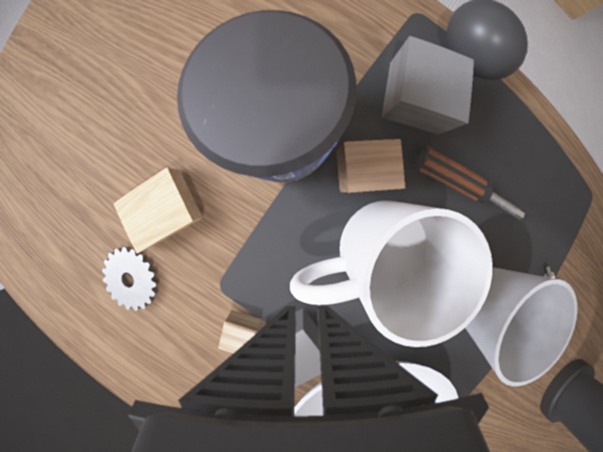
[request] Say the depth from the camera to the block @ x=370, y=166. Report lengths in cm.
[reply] 17.6
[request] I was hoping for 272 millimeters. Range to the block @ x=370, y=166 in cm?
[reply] 17.6
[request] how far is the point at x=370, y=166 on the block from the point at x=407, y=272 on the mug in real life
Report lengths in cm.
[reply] 9.6
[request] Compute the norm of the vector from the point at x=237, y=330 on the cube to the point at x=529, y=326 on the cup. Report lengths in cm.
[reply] 23.3
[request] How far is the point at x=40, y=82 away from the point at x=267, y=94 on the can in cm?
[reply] 30.1
